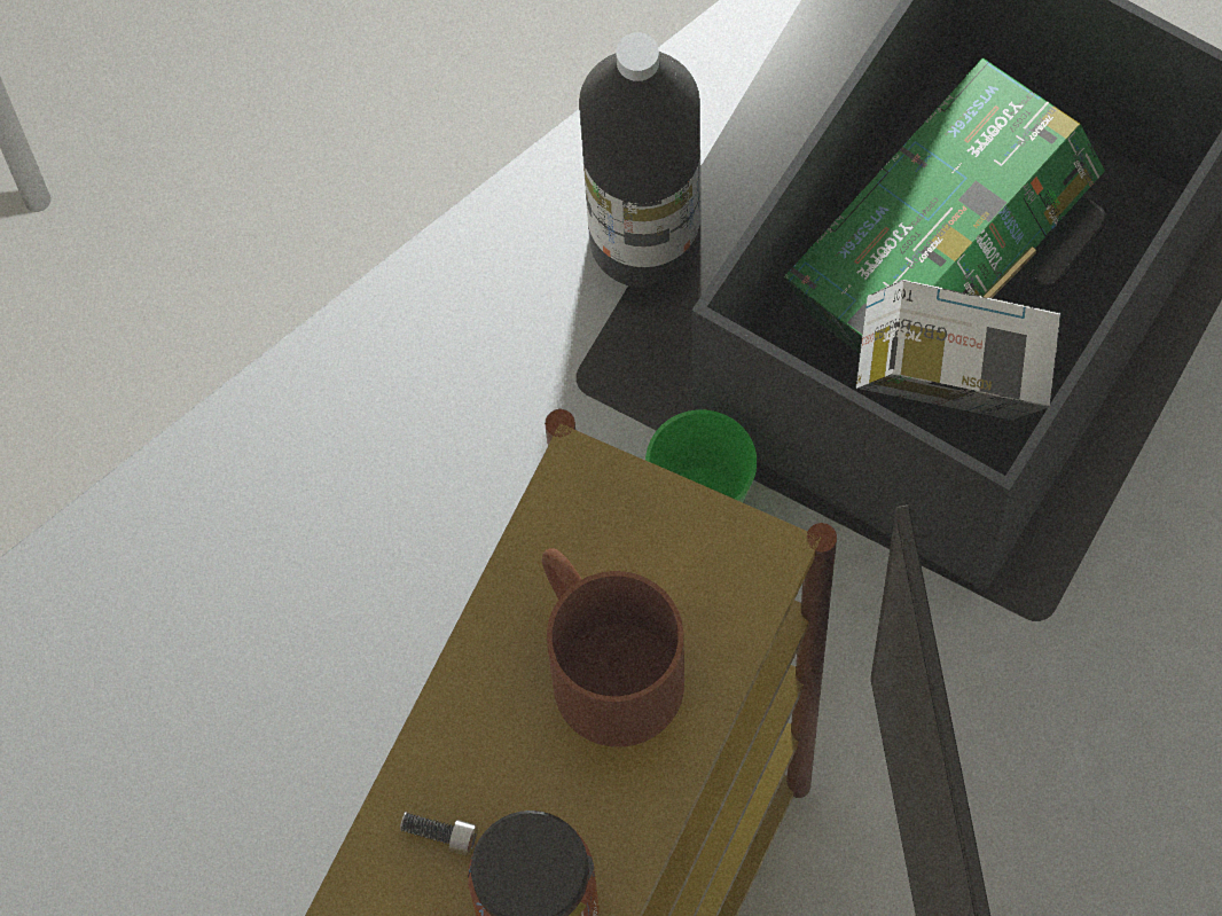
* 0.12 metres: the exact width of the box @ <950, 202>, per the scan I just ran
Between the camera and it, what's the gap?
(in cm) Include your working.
Actual span: about 12.0 cm, as given
Edges: (885, 165), (1003, 273)
Span in the image = sqrt((1003 - 885)^2 + (273 - 165)^2) = 160 px
Focal length: about 3420 px
Distance = focal length * actual span / span in the image = 3420 * 12.0 / 160 = 256.5 cm
